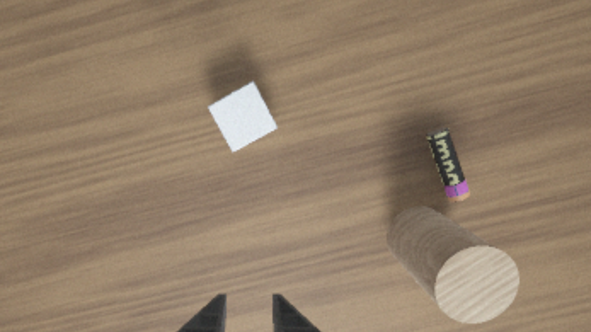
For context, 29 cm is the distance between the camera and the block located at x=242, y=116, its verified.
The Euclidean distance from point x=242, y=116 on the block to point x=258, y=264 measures 12.2 cm.
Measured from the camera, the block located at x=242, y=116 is 29 cm away.
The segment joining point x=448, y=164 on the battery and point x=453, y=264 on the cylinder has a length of 9.5 cm.
